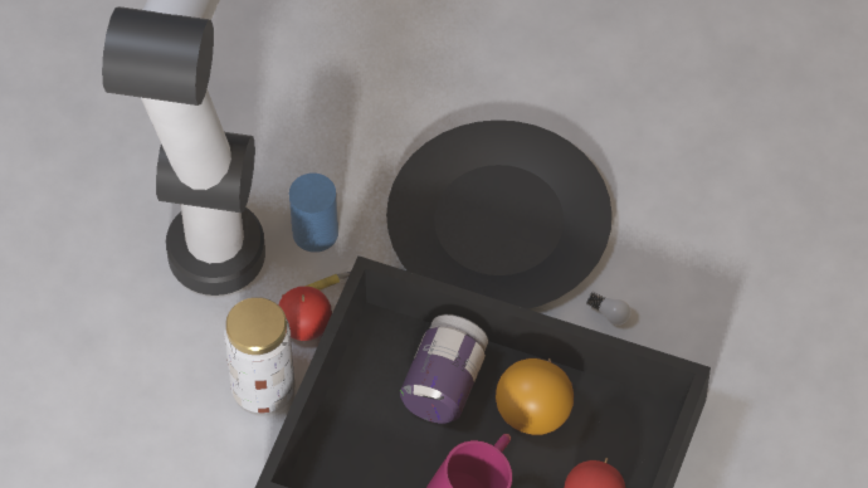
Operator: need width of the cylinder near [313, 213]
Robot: roughly 0.05 m
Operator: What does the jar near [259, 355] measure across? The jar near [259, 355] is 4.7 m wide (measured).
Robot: 4.7 m can't be right. It looks like about 0.07 m.
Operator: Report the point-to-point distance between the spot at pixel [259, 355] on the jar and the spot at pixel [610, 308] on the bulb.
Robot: About 0.4 m, straight-line.
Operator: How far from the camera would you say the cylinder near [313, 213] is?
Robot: 3.52 m or so.
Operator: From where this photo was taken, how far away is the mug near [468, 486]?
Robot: It's about 3.41 m away.
